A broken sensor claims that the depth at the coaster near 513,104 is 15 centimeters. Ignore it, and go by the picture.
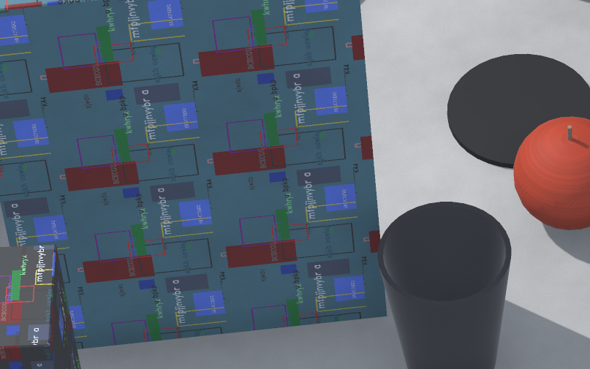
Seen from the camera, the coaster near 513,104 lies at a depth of 200 centimeters.
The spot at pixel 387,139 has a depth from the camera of 199 centimeters.
